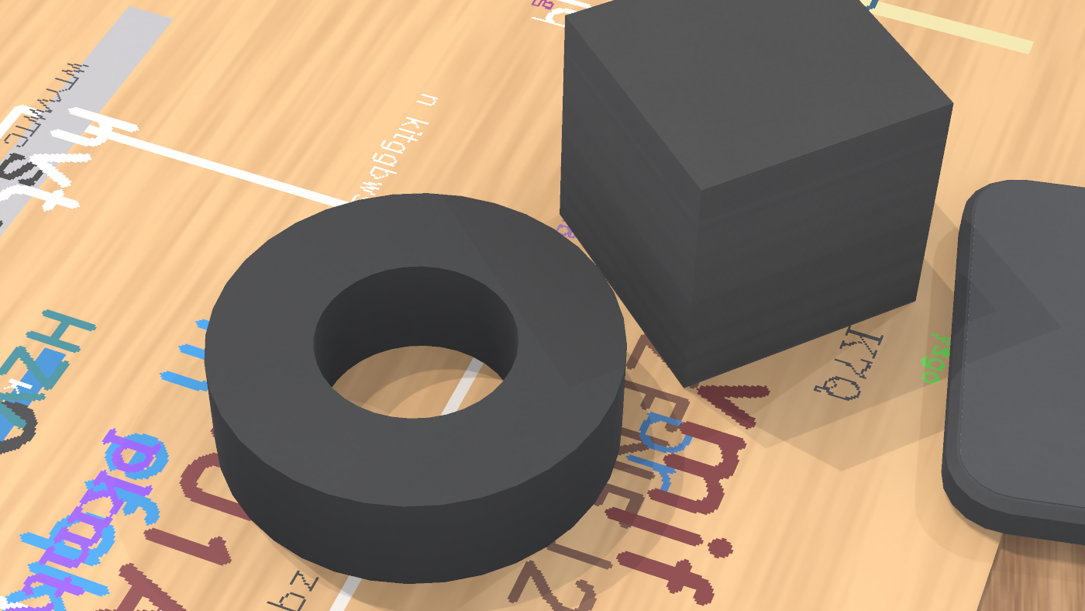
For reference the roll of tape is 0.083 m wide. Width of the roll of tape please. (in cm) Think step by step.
True size ≈ 8.3 cm (given)
Answer: 8.3 cm
